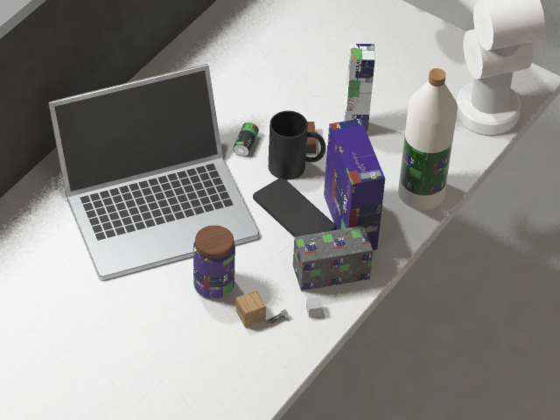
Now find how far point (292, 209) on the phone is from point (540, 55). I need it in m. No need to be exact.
1.7
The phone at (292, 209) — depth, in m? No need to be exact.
3.4
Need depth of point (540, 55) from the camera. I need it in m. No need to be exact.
4.9
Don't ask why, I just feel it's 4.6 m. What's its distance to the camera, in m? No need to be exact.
4.9
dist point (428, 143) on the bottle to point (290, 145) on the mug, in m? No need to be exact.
0.3
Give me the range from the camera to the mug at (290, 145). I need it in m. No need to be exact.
3.4
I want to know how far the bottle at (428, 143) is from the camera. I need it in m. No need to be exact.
3.3
